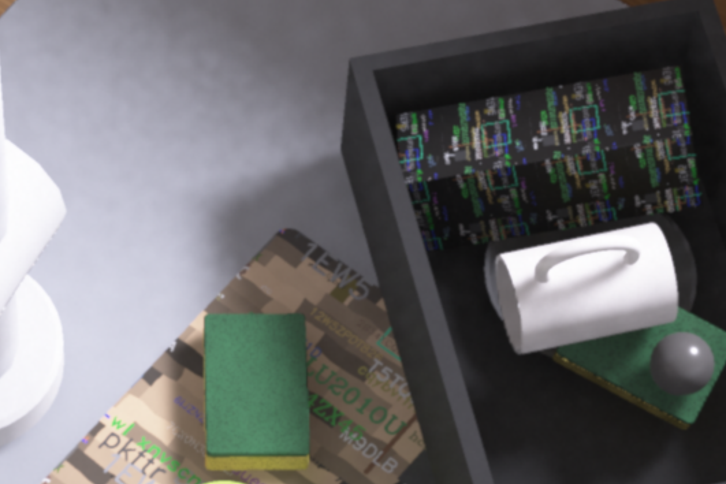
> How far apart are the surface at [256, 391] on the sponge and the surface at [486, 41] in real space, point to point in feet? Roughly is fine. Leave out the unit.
1
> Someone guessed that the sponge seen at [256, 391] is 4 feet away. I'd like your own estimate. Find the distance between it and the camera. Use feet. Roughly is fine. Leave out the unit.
7
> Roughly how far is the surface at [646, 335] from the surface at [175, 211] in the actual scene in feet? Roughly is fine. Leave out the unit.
1
